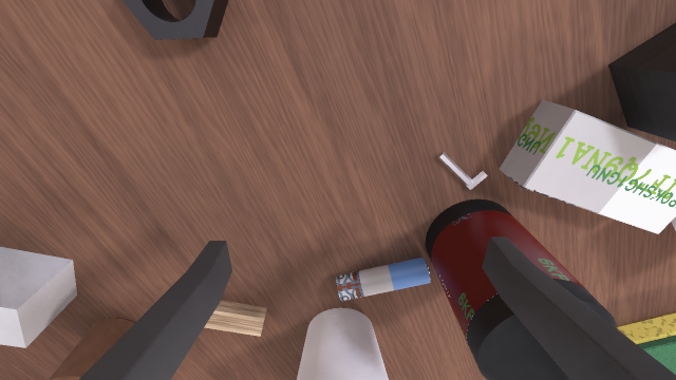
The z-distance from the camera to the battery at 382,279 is 21.7 cm.
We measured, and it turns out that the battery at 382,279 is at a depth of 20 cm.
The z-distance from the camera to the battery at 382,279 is 20 cm.
